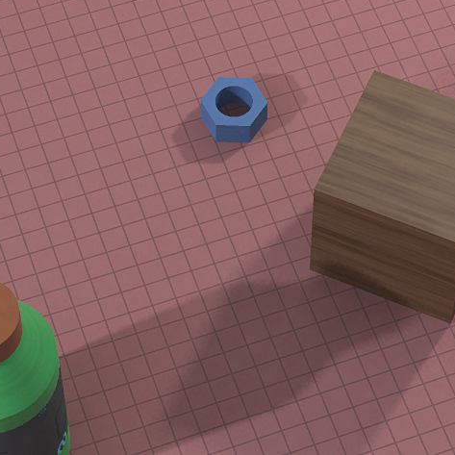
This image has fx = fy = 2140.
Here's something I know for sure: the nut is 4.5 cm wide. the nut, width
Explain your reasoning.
Actual span ~ 4.5 cm, as given
Answer: 4.5 cm
